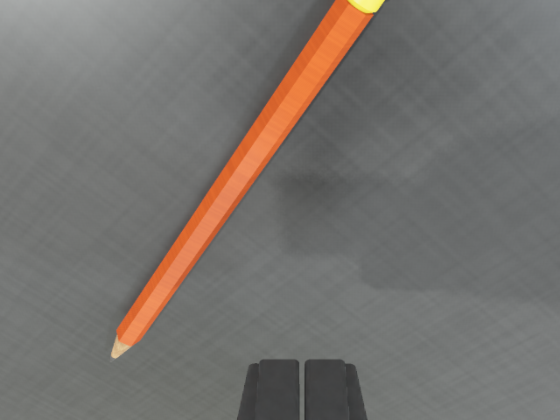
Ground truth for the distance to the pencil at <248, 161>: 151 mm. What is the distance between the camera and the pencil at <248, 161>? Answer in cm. 15.1 centimetres
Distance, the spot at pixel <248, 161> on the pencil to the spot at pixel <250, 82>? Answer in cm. 1.9 centimetres
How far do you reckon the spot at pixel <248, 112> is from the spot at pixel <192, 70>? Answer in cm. 1.7 centimetres
